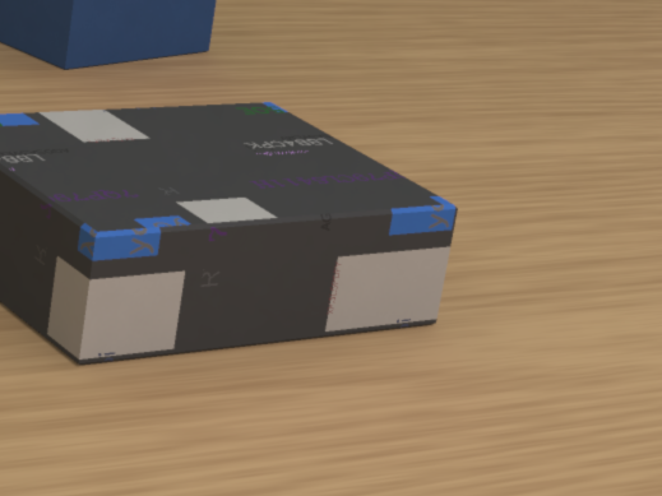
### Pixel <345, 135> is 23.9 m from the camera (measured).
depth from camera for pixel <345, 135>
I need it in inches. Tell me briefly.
Roughly 23.9 inches. The 23.9 m figure must have the wrong number or unit.

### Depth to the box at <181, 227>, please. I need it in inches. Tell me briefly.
It's roughly 17.3 inches from the lens.

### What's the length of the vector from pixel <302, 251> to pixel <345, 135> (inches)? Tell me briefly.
approx 6 inches

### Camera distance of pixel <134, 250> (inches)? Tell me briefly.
Somewhere near 17.1 inches.

